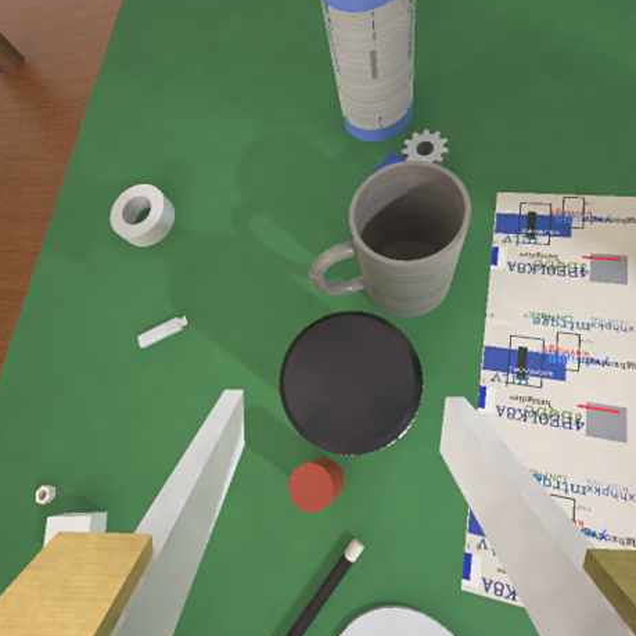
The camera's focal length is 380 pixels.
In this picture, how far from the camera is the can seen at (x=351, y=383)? 19 centimeters.
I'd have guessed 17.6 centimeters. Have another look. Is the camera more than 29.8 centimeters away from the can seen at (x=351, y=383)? No.
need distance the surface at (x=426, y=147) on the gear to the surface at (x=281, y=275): 16.7 centimeters.
